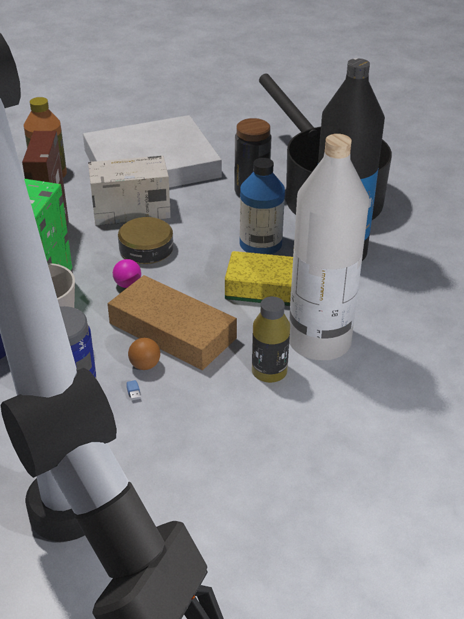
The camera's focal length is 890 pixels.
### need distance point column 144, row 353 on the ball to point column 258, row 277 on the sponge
~0.222 meters

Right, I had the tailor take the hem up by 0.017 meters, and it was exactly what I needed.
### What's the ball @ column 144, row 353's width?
~0.041 meters

